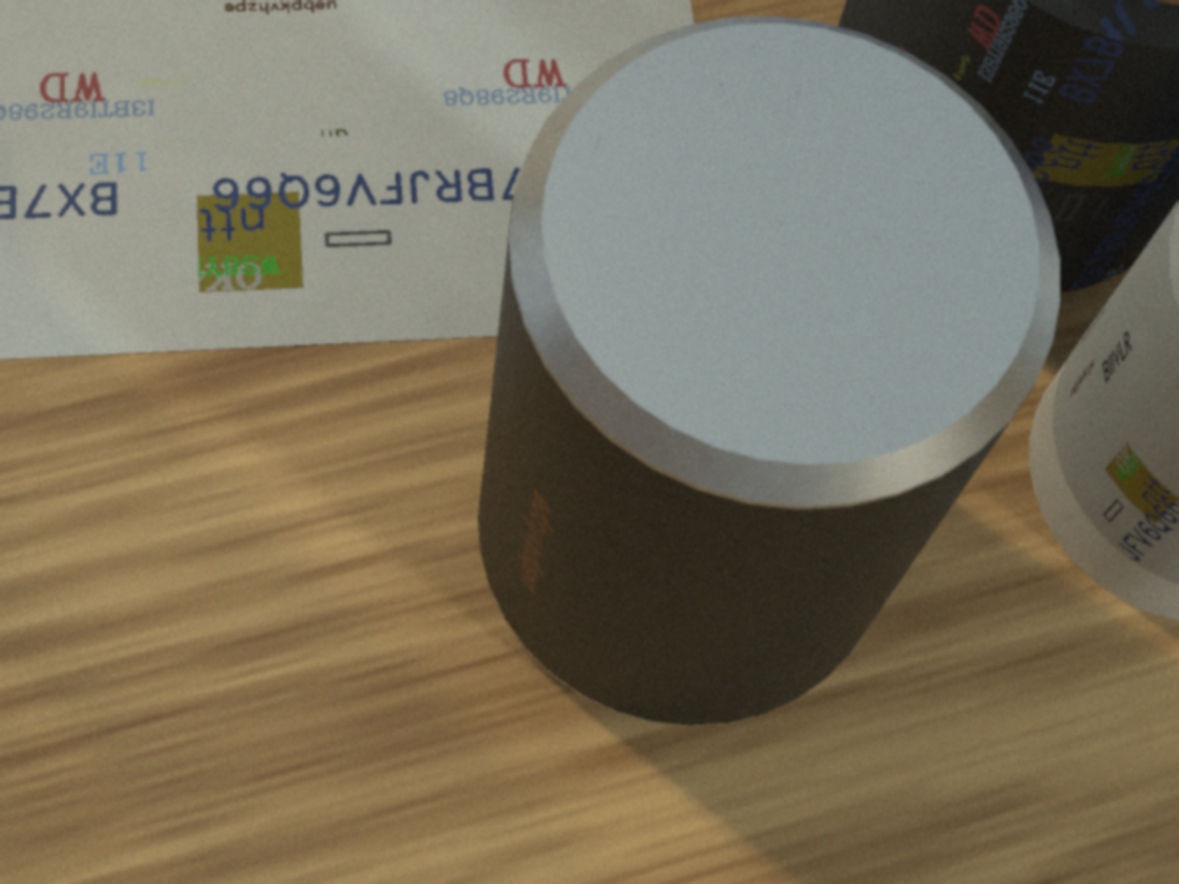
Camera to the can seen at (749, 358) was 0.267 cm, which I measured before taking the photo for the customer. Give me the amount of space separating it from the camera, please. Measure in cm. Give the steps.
0.267 cm can't be right, so I'll go by the picture.
True size ≈ 7.2 cm
Endpoints: (497, 346), (1022, 403)
Size in the image = sqrt((1022 - 497)^2 + (403 - 346)^2) = 528 px
Focal length ≈ 2000 px
Distance from the camera = focal length * true size / size in the image = 2000 * 7.2 / 528 = 27.3 cm
